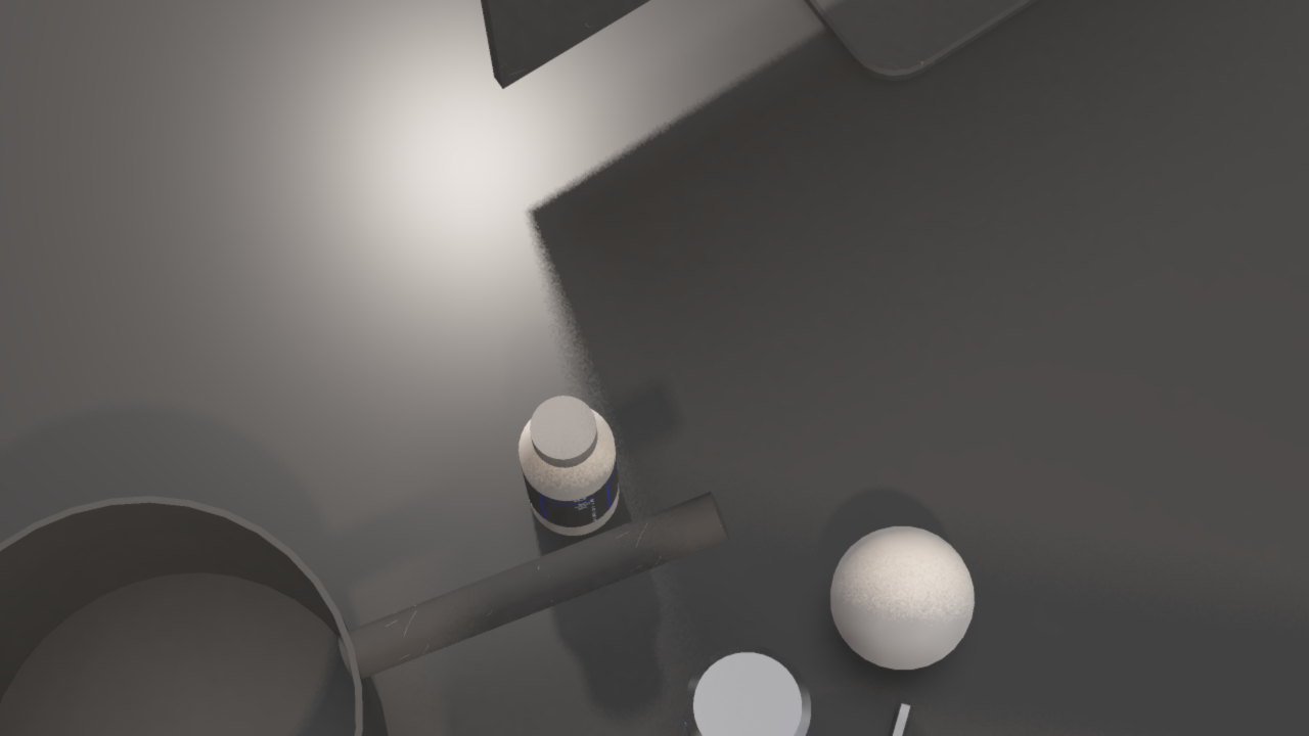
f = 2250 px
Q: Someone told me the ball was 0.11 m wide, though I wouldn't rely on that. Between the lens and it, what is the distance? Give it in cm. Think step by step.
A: Actual size ≈ 6.5 cm
Edges: (830, 598), (974, 598)
Apparent size = 974 − 830 = 144 px
Distance = focal length × actual size ÷ apparent size = 2250 × 6.5 ÷ 144 = 101.6 cm
